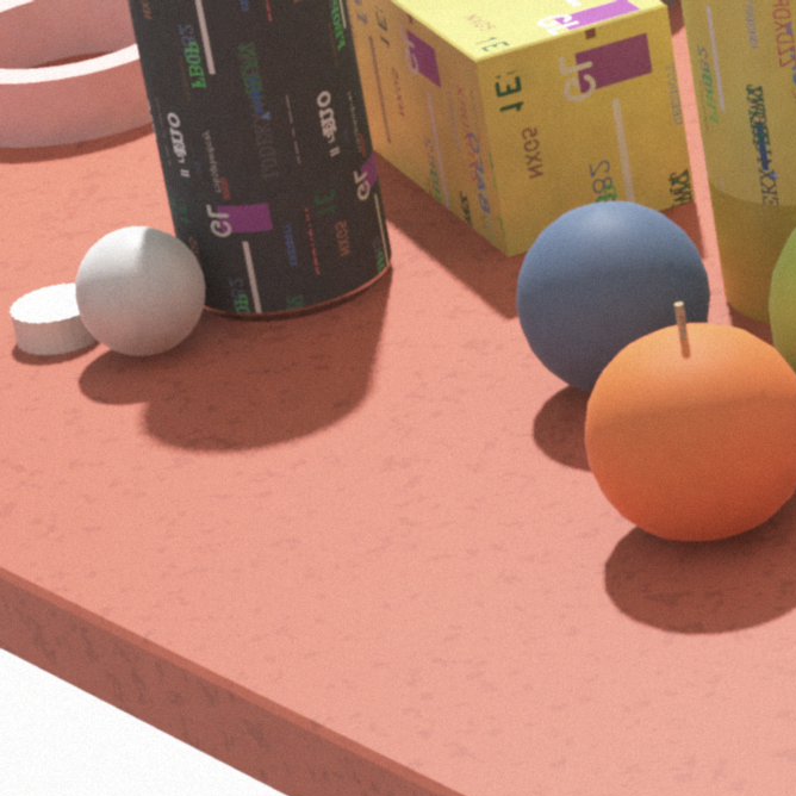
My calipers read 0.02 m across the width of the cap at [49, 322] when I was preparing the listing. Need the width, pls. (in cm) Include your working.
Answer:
True size = 2.0 cm (from the question)
So the width is 2.0 cm.
